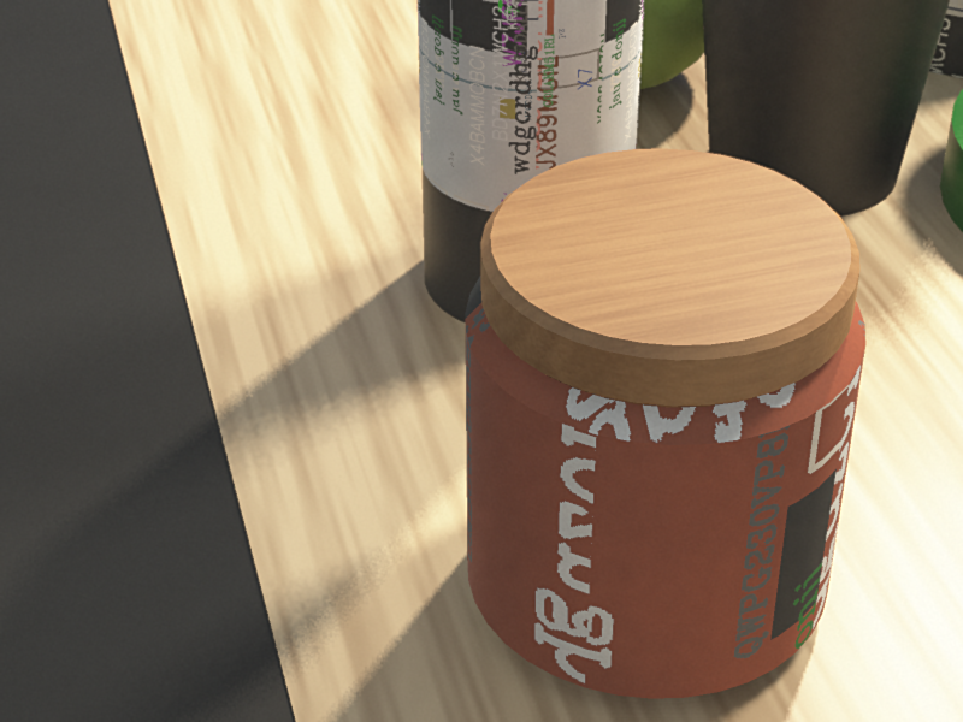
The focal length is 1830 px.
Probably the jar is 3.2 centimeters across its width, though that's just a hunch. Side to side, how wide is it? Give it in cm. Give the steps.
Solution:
Distance ≈ 38.6 cm
Edges: (466, 424), (852, 424)
Size in the image = 852 - 466 = 386 px
True size = distance * size in the image / focal length = 38.6 * 386 / 1830 = 8.1 cm
